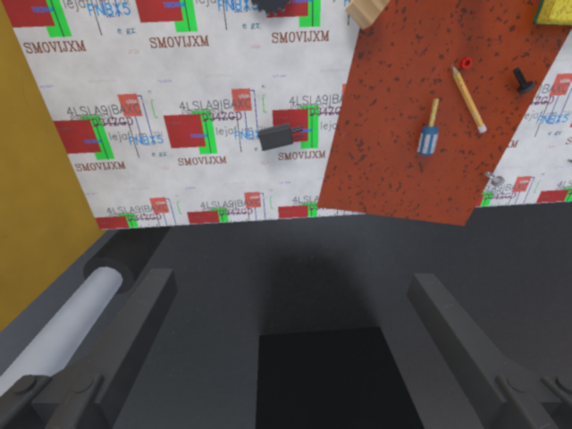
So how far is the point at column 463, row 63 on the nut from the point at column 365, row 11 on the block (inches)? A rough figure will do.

~7 in

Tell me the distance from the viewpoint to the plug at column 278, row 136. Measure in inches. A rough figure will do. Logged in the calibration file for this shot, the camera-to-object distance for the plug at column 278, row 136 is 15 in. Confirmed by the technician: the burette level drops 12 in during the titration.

15 in

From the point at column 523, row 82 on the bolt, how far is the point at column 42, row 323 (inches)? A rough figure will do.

~96 in

